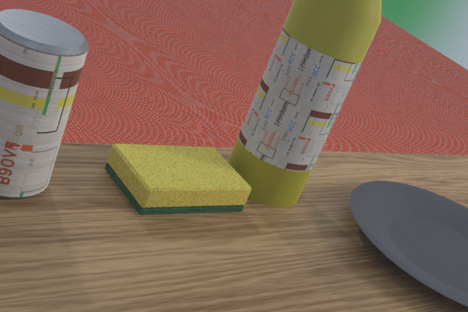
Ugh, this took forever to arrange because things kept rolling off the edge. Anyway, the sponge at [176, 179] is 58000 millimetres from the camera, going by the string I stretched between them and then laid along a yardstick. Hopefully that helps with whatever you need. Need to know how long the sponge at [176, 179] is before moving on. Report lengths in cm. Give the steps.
58000 millimetres can't be right, so I'll go by the picture.
Distance ≈ 61.0 cm
Edge pixels: (112, 178), (247, 183)
Apparent span = sqrt((247 - 112)^2 + (183 - 178)^2) = 135 px
Focal length ≈ 730 px
True span = distance * apparent span / focal length = 61.0 * 135 / 730 = 11.3 cm
